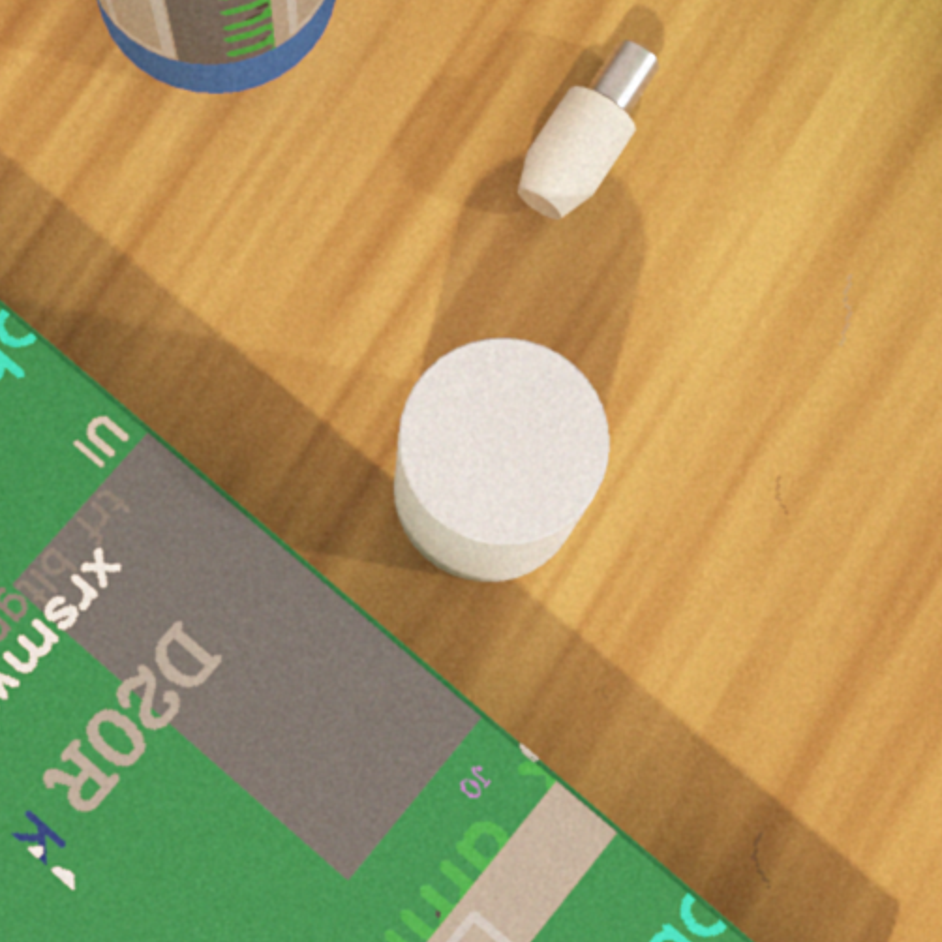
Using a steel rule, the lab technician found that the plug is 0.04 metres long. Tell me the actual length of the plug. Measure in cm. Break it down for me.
Actual size ≈ 4.0 cm (as stated)
So the length is 4.0 cm.
